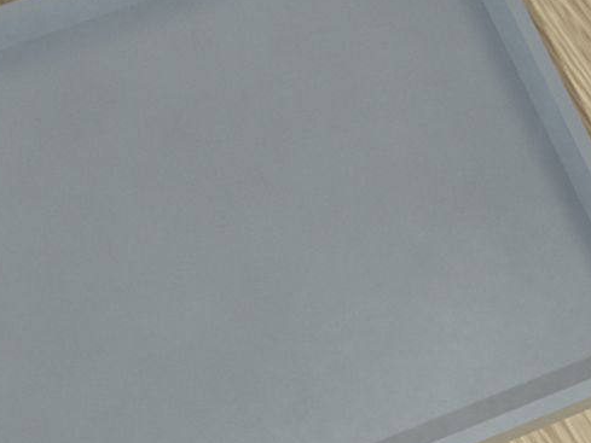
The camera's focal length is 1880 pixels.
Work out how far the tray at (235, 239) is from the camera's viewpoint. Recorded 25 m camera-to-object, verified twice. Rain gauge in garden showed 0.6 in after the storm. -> I think there's been a mix-up: it looks like 25.4 in, not 25 m.
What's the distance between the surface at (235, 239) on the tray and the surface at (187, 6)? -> about 3.5 in
